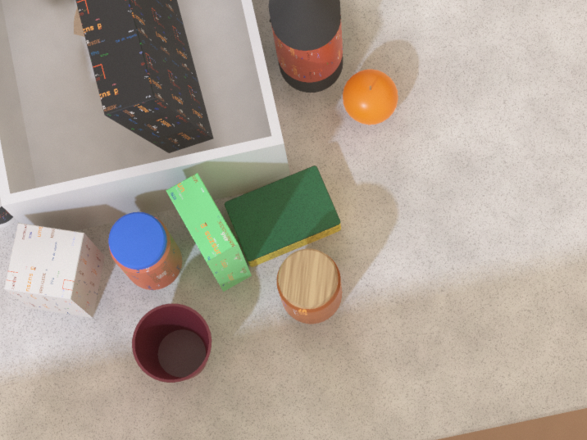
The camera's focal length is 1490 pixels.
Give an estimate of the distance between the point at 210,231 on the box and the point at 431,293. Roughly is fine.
about 0.3 m
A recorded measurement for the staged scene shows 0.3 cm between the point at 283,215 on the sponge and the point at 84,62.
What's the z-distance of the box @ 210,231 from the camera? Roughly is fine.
about 1.5 m
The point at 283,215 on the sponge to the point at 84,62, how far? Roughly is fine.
It looks closer to 0.3 m, so I'd double-check that 0.3 cm.
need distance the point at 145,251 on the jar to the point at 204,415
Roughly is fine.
about 0.2 m
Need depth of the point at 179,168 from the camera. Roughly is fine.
about 1.6 m
